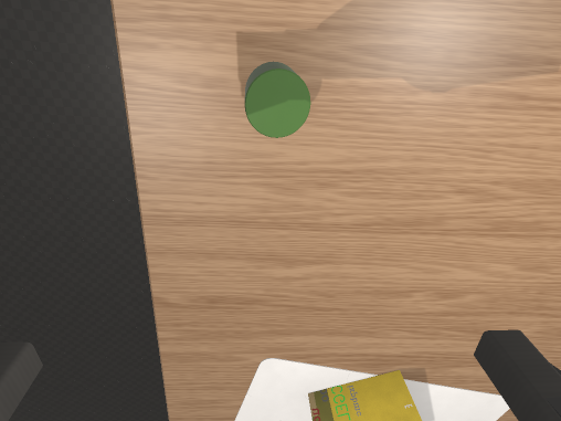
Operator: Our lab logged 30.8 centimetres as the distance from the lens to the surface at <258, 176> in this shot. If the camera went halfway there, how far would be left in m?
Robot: That comes to 0.154 m.
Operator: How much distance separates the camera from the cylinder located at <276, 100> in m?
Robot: The depth is 0.23 m.
